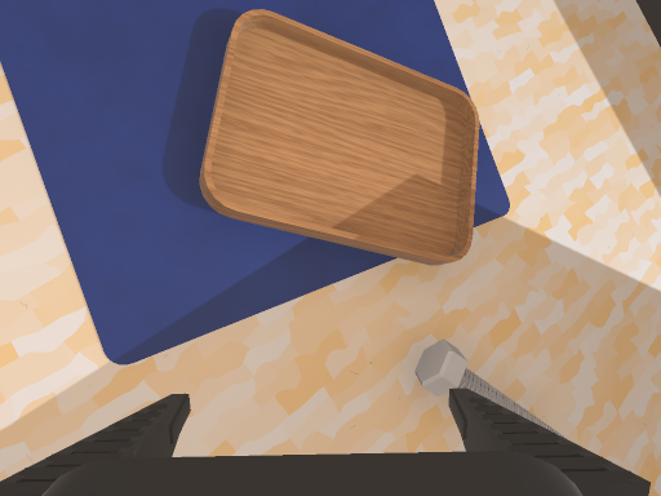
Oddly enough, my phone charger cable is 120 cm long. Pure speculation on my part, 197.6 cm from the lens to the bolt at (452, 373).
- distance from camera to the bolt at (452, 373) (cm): 29.9
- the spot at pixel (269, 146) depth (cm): 30.4
